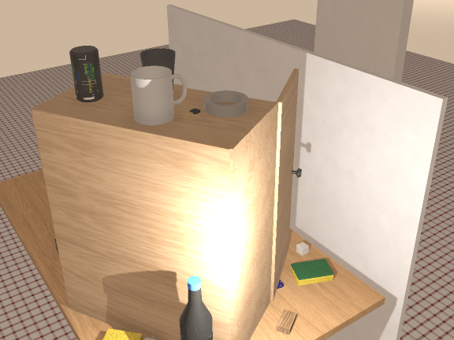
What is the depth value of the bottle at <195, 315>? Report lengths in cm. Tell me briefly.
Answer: 118.7 centimeters or so.
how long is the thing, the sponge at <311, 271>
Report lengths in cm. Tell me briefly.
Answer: Somewhere around 11.8 centimeters.
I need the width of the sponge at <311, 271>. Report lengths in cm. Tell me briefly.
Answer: 7.4 centimeters, roughly.
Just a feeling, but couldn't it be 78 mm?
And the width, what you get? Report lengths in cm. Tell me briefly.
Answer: I'd estimate 7.4 centimeters.
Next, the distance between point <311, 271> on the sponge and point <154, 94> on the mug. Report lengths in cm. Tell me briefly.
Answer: roughly 80.4 centimeters
